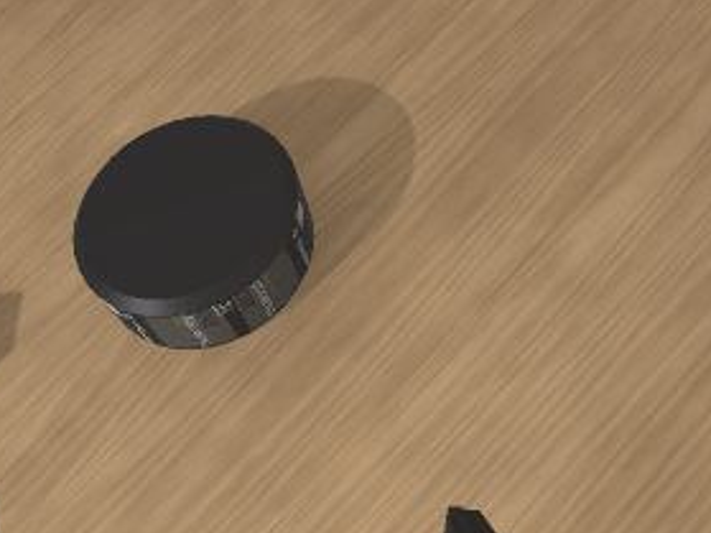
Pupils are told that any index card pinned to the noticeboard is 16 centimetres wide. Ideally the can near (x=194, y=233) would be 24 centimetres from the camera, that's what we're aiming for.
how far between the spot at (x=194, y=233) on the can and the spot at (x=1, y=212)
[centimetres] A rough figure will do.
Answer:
12
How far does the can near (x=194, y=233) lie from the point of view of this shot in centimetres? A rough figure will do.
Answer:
25
